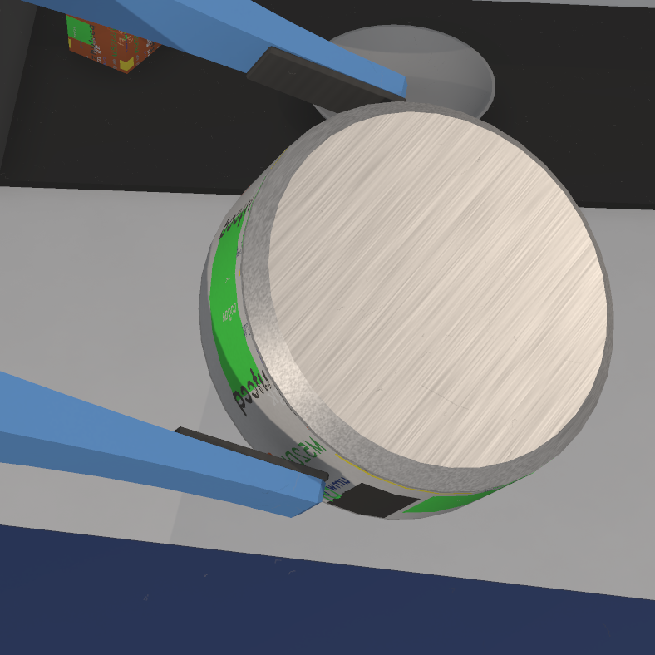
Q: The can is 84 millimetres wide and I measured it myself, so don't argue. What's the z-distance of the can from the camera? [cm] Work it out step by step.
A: Physical span ≈ 8.4 cm (given)
Endpoints: (263, 171), (551, 459)
Span in the image = √((551 - 263)² + (459 - 171)²) = 407 px
Focal length ≈ 2000 px
Depth = focal length × physical span / span in the image = 2000 × 8.4 / 407 = 41.3 cm
